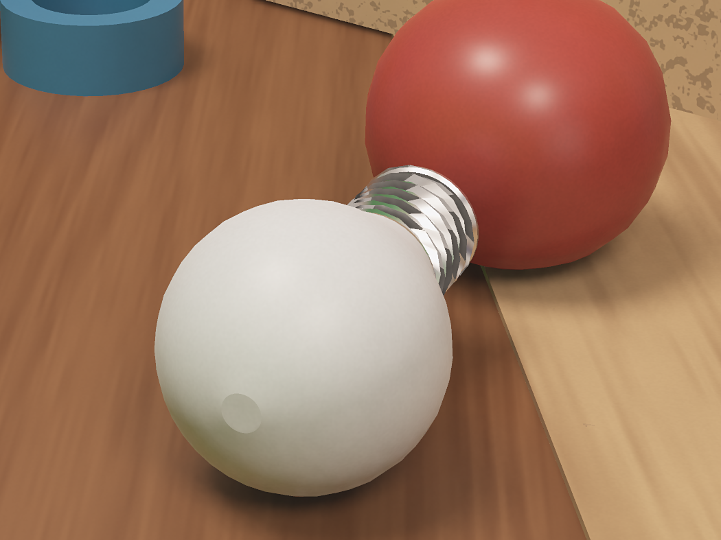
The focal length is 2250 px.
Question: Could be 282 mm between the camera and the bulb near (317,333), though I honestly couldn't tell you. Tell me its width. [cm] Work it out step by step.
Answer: Distance ≈ 38.6 cm
Edges: (165, 292), (451, 351)
Apparent size = √((451 − 165)² + (351 − 292)²) = 292 px
Physical size = distance × apparent size / focal length = 38.6 × 292 / 2250 = 5.0 cm
